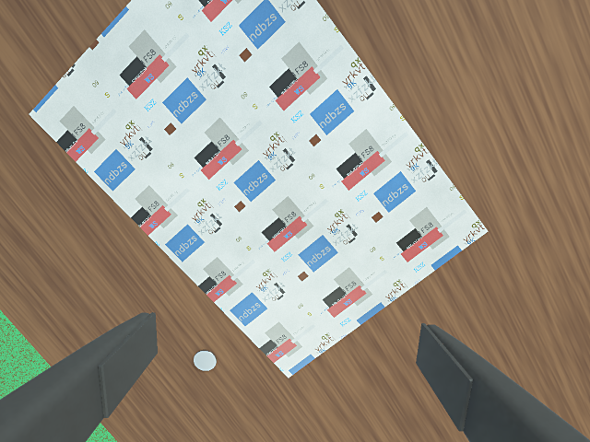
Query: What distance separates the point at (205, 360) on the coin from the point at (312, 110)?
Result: 9in.
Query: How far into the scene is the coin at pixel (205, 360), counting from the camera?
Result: 9.2in.
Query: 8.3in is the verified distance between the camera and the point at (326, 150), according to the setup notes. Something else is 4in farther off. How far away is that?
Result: 12.3in.
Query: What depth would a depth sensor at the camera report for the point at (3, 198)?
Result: 8.8in.
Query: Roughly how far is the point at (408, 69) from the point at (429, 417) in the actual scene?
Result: 12.5in.
